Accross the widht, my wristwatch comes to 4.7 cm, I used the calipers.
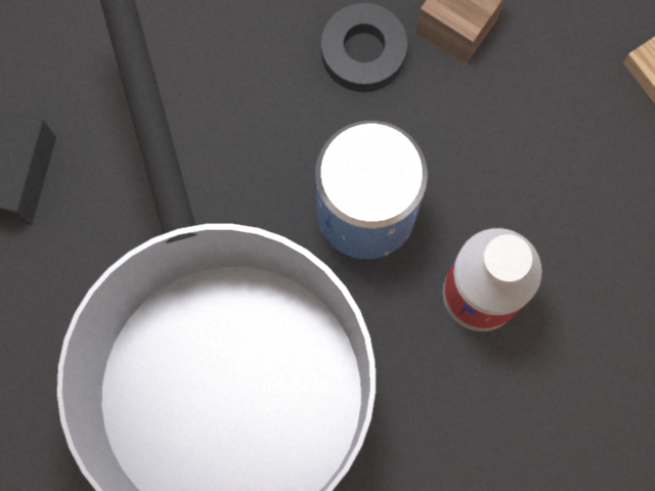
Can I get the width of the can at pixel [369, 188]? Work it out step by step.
Depth ≈ 73.6 cm
Edge pixels: (316, 189), (425, 189)
Size in pixels = 425 − 316 = 109 px
Focal length ≈ 1120 px
Real size = depth × size in pixels ÷ focal length = 73.6 × 109 ÷ 1120 = 7.2 cm
